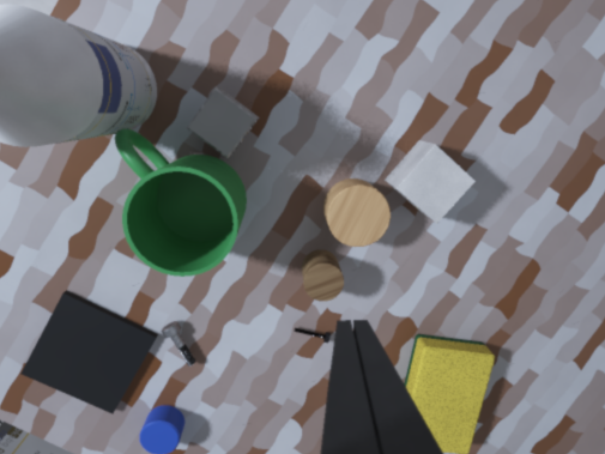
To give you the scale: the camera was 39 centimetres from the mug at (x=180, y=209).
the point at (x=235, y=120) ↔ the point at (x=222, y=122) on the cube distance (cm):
1
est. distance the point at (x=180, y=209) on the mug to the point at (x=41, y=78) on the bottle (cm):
18
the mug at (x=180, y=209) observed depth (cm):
39
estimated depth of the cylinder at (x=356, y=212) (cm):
36
